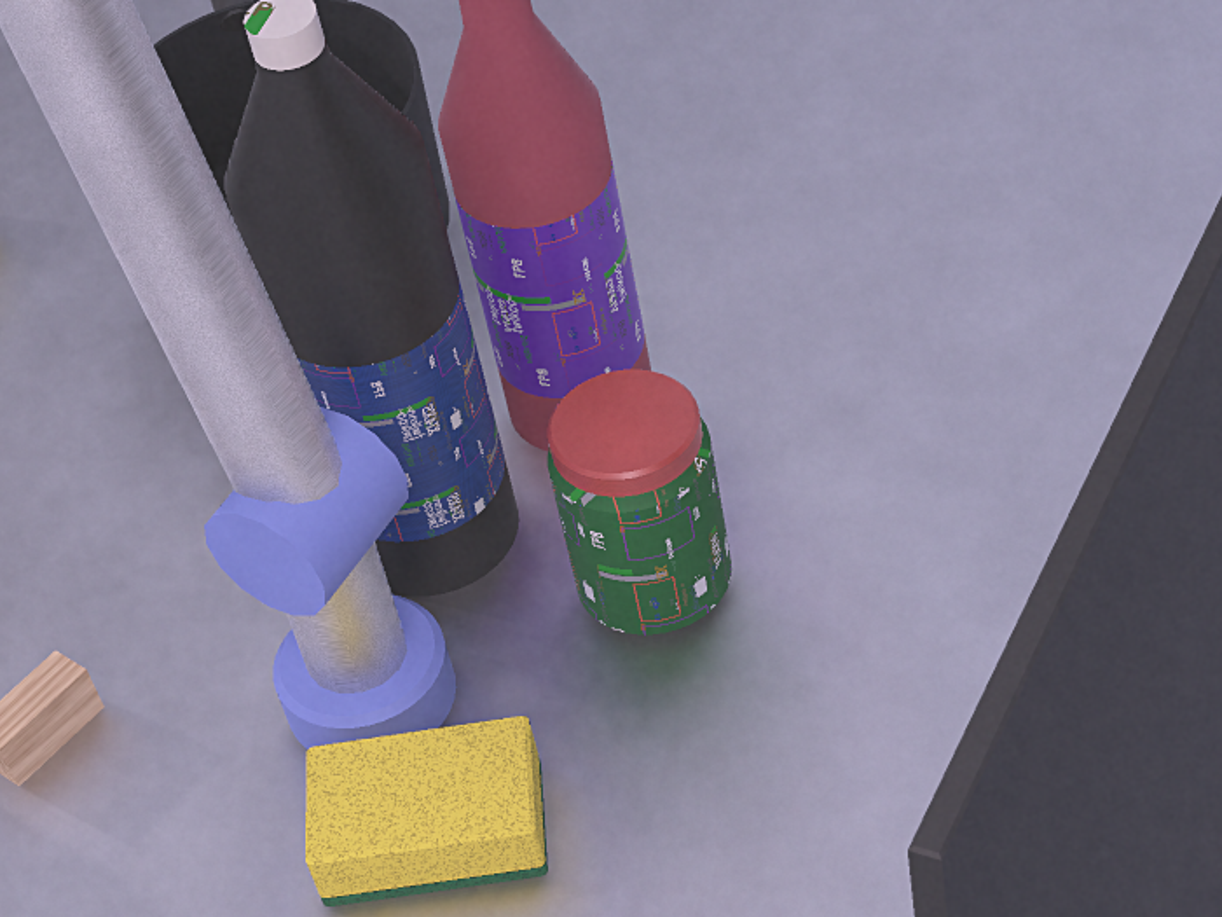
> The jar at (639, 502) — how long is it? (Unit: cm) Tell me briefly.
The overall length of the jar at (639, 502) works out to 12.4 cm.
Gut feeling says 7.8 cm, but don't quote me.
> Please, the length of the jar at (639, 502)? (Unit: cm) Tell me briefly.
The longest visible dimension of the jar at (639, 502) is 12.4 cm.
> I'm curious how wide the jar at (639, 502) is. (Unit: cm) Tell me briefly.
For the jar at (639, 502), the width is 7.3 cm.
